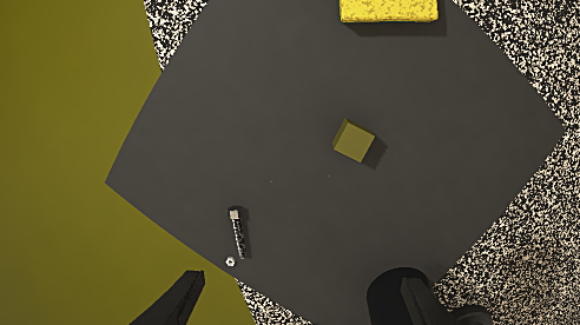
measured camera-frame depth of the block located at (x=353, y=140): 0.32 m
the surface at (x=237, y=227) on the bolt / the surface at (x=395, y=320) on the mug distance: 0.2 m
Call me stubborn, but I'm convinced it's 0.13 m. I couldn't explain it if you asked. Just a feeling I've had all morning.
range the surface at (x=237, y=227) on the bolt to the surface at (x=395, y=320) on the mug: 0.2 m
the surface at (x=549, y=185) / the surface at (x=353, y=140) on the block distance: 0.28 m
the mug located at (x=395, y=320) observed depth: 0.31 m
